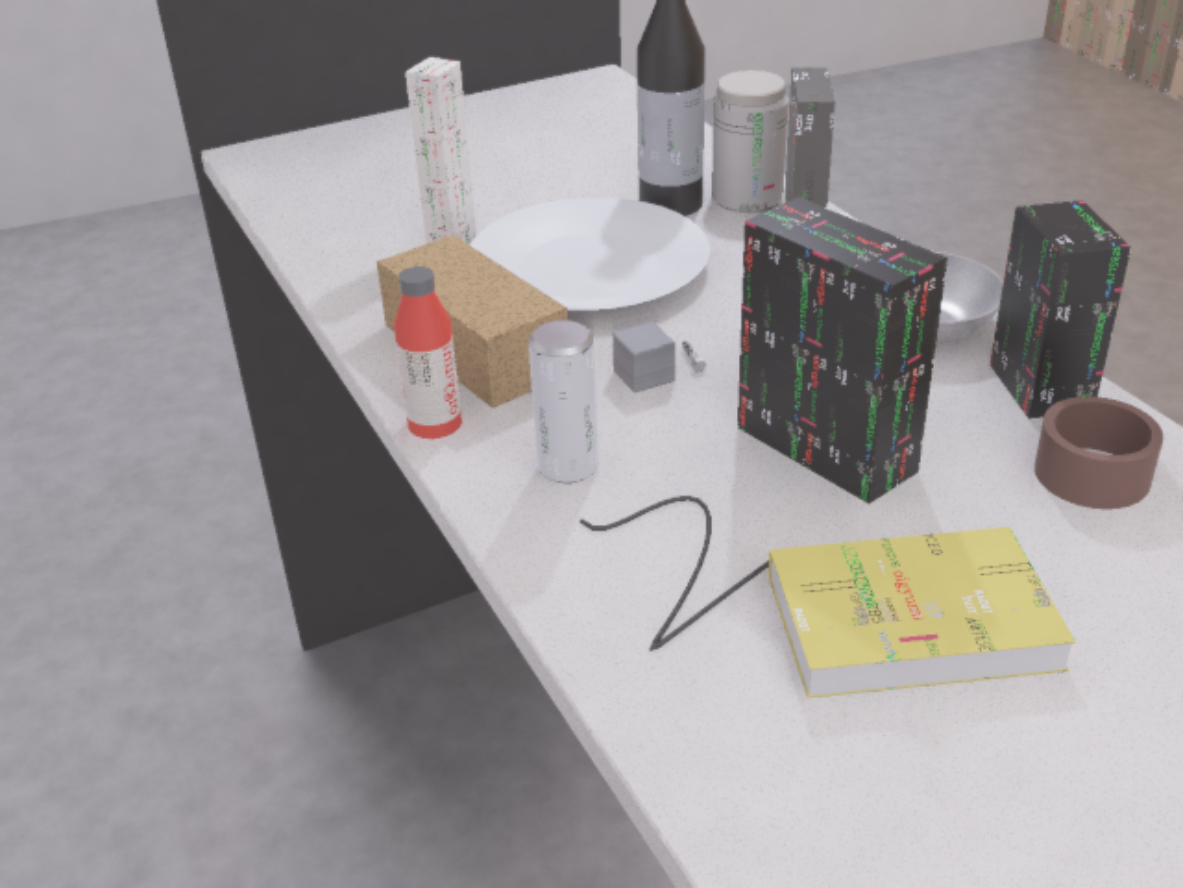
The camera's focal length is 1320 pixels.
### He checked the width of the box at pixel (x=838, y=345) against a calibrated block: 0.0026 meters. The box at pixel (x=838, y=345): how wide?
Roughly 0.162 meters. The 0.0026 meters figure must have the wrong number or unit.

